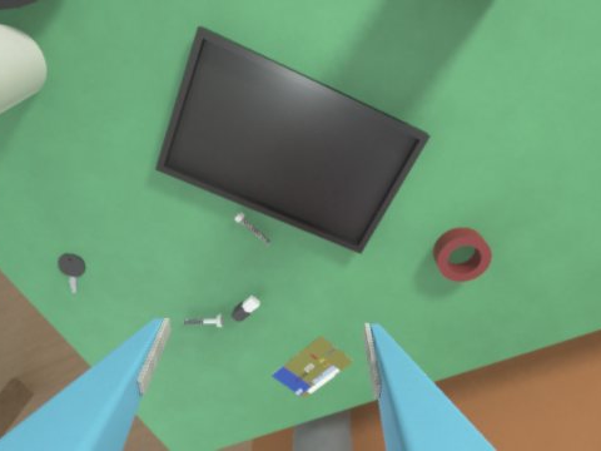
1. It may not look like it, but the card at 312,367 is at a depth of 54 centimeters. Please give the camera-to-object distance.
54 centimeters
